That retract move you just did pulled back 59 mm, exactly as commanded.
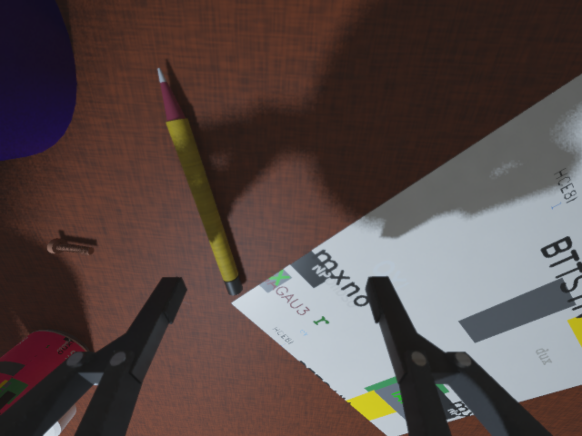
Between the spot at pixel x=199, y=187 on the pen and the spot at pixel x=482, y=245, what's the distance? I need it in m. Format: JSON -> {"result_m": 0.156}
